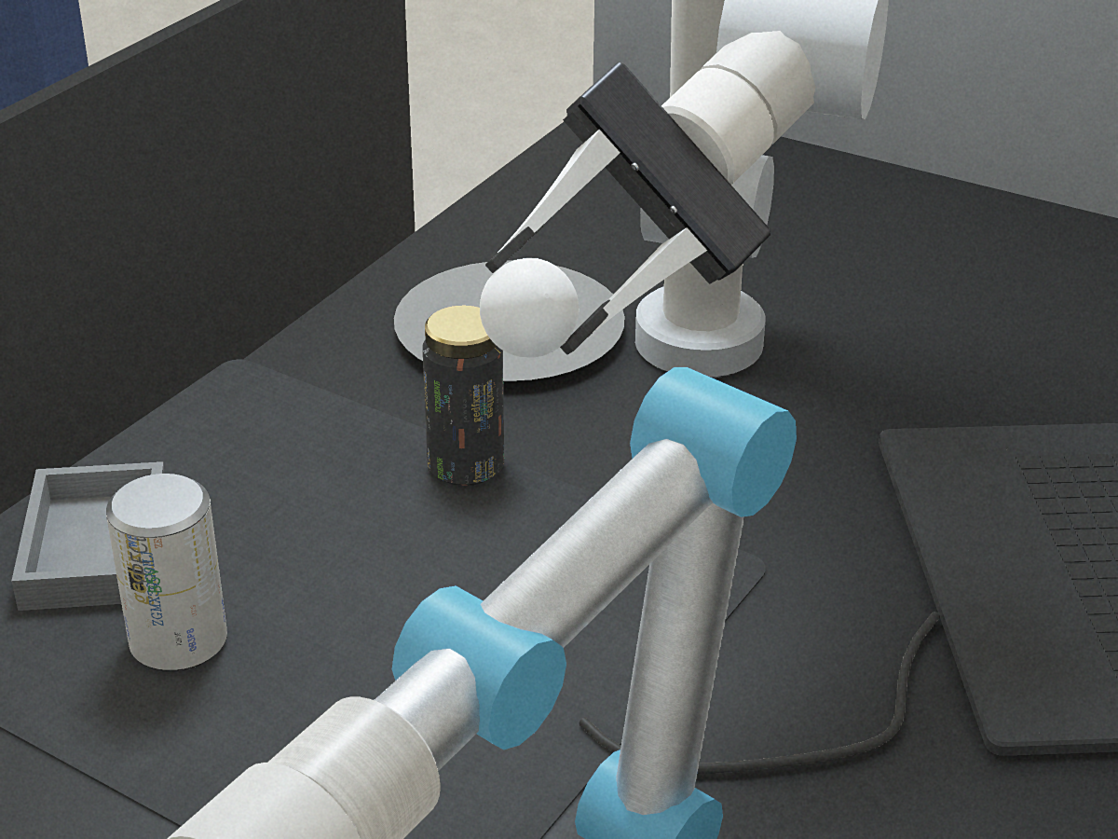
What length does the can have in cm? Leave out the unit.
13.3
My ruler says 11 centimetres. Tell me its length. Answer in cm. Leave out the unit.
11
